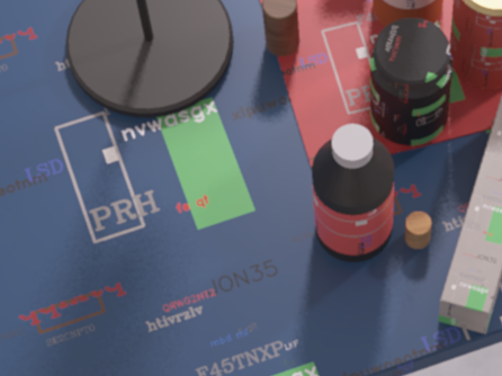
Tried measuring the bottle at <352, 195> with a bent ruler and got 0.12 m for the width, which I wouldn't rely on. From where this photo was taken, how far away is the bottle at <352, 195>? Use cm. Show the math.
True span: about 6.0 cm
Endpoints: (313, 193), (393, 193)
Span in pixels = 393 - 313 = 80 px
Focal length: about 1800 px
Distance from the camera = focal length * true span / span in pixels = 1800 * 6.0 / 80 = 135.0 cm
